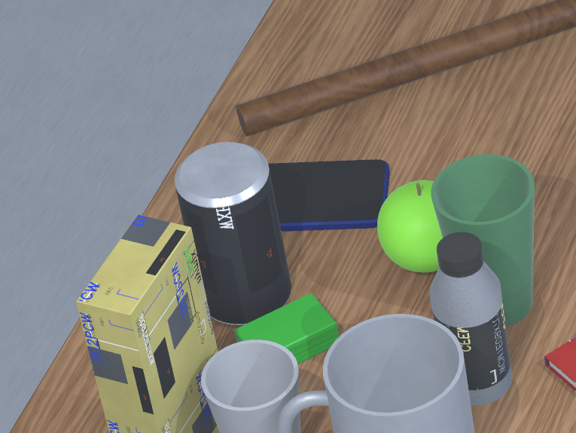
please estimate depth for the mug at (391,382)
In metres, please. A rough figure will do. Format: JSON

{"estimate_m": 2.1}

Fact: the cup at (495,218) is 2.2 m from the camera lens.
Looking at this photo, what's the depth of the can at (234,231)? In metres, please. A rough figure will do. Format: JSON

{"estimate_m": 2.2}

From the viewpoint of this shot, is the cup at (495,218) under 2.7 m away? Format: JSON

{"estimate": true}

